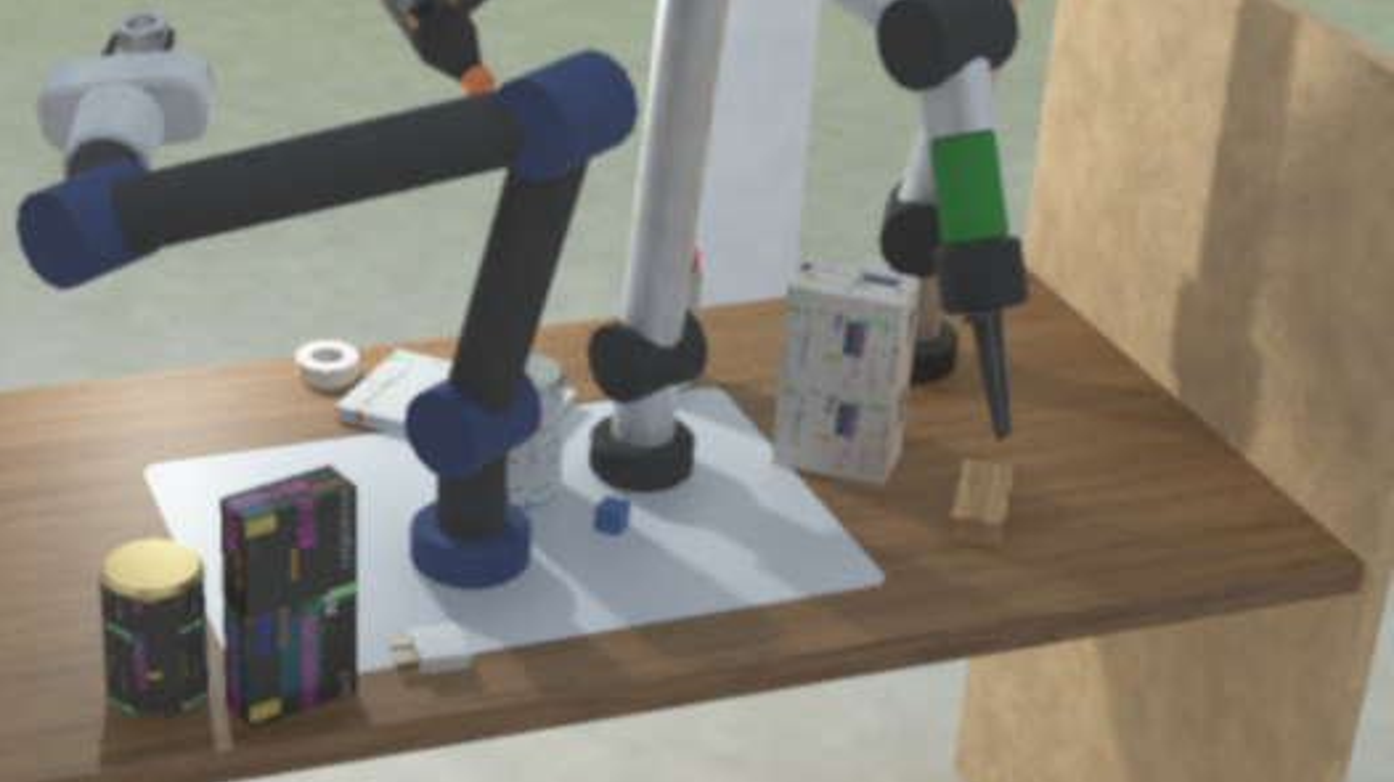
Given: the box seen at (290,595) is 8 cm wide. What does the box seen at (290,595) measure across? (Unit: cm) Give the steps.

Real size ~ 8.0 cm (given)
No estimate is needed, so the answer is 8.0 cm.
